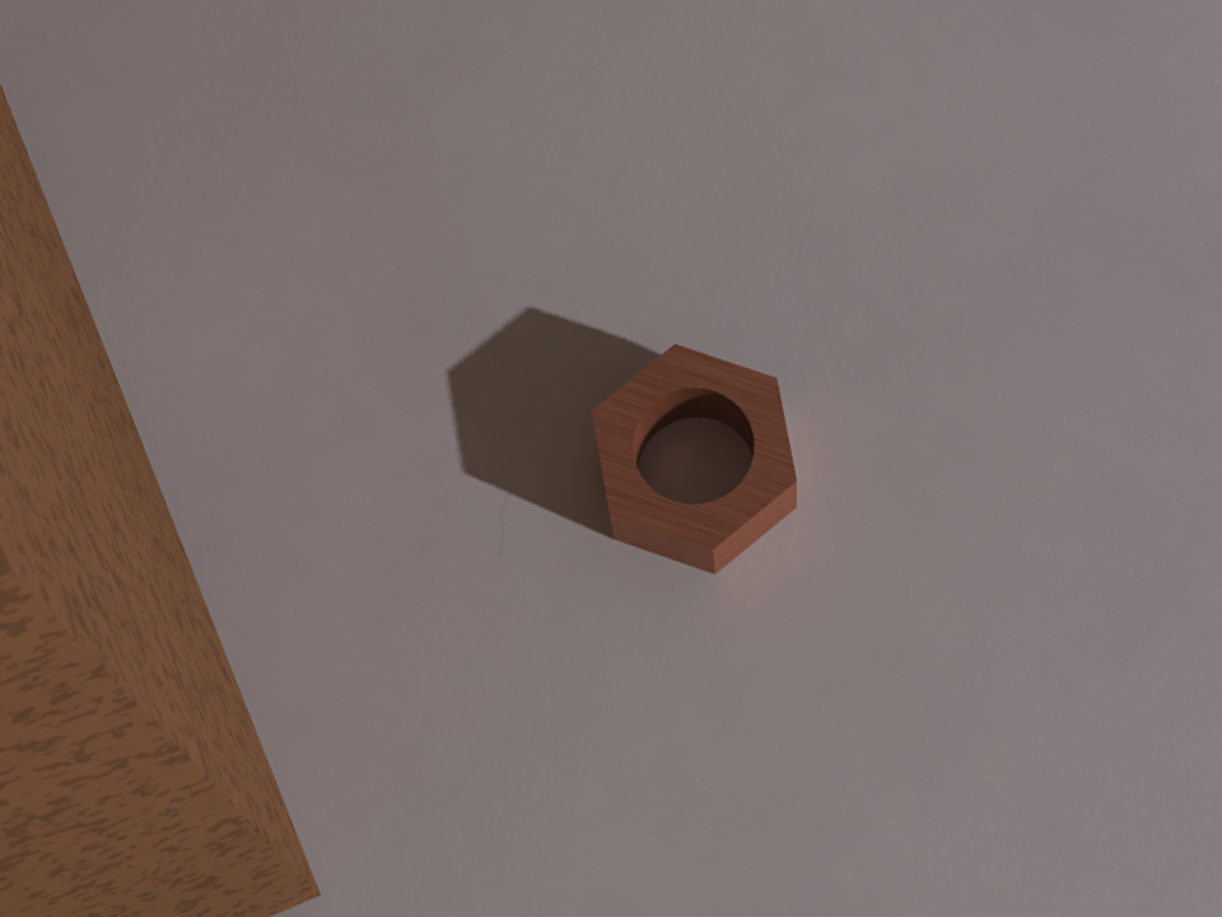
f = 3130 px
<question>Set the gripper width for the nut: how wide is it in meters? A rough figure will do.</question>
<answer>0.03m</answer>
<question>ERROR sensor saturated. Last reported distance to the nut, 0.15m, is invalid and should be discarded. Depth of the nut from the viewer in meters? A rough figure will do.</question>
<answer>0.54m</answer>
